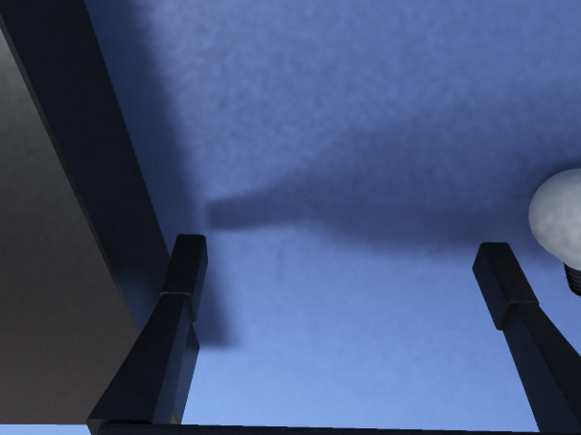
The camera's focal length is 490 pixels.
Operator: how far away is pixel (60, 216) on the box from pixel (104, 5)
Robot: ~5.6 cm
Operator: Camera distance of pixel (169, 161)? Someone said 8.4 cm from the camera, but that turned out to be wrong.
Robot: ~15.8 cm
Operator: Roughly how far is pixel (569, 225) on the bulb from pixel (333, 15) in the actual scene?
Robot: ~8.5 cm
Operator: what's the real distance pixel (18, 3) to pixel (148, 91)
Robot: ~4.5 cm
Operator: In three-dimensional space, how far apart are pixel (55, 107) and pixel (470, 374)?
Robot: ~19.5 cm
